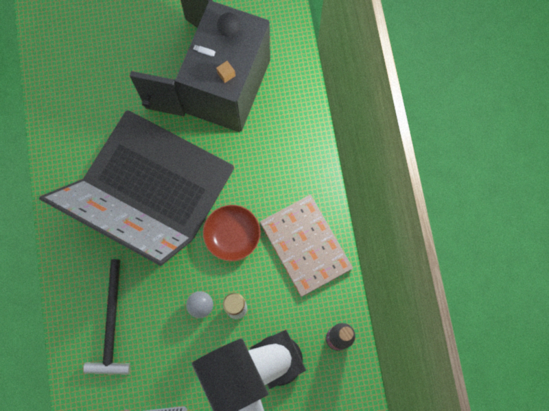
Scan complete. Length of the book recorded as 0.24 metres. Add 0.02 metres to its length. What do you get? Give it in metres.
That would be 0.26 metres.
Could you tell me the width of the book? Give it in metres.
0.17 metres
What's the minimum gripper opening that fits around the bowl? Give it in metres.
0.16 metres wide.
